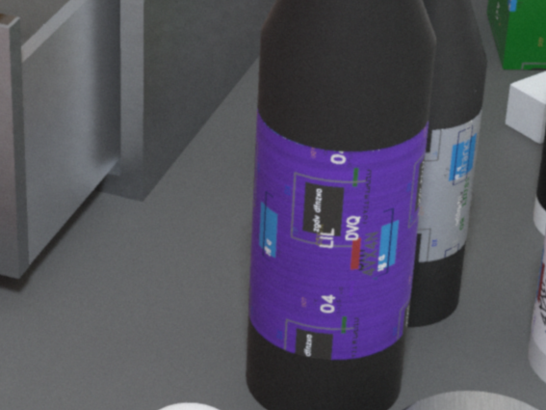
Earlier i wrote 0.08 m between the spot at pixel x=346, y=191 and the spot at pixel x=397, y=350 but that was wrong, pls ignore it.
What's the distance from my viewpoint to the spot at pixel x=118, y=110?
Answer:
around 1.02 m
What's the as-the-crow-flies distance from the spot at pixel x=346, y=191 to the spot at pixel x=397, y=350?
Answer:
around 0.1 m
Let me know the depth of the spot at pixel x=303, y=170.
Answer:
around 0.79 m
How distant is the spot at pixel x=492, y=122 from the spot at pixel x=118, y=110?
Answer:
around 0.24 m
